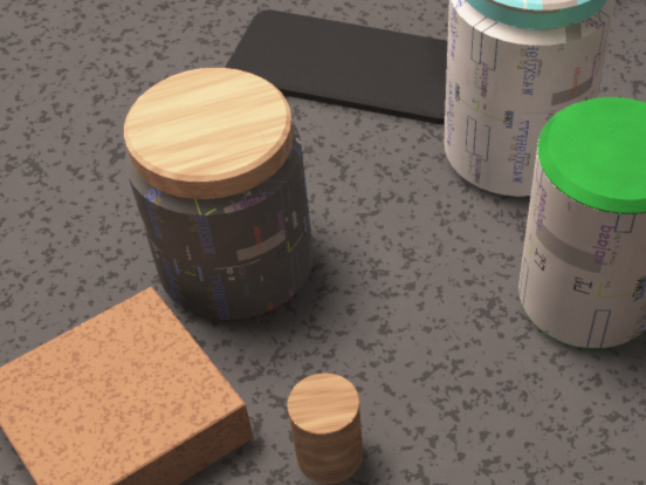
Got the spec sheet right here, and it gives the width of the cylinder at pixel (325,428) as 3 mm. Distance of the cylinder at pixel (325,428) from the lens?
44.7 centimetres
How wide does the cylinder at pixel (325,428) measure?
That 3 mm doesn't fit this picture. I'd estimate 3 centimetres.
